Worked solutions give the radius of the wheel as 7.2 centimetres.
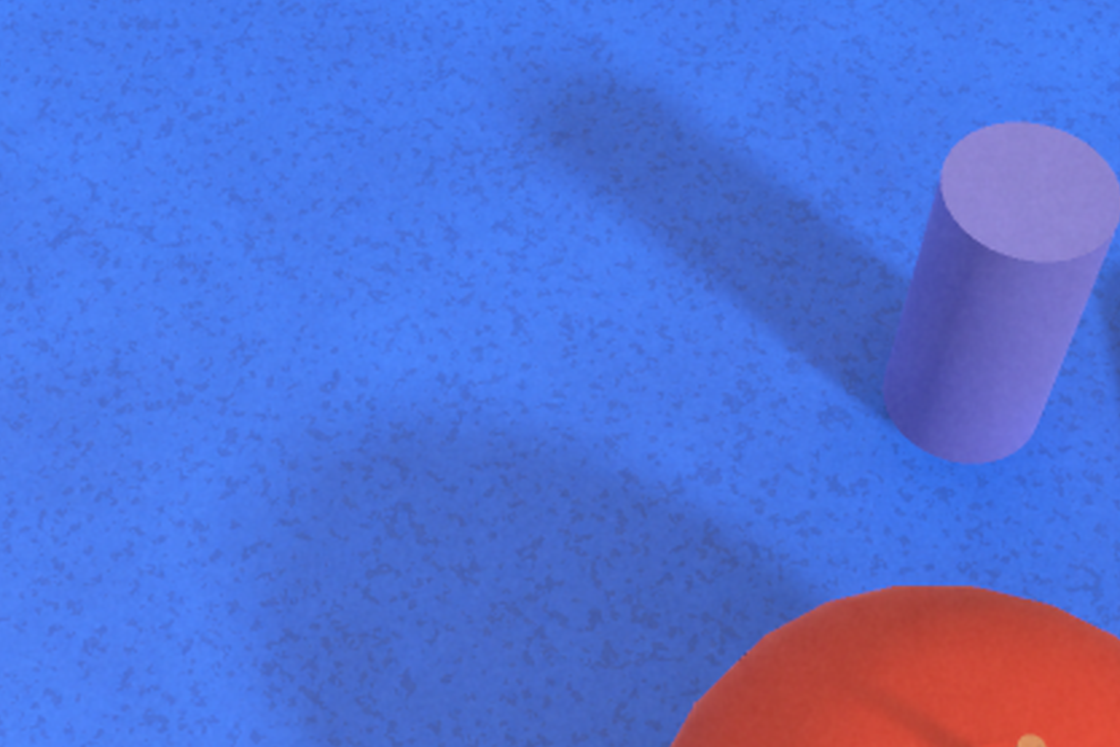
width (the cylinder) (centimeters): 2.1
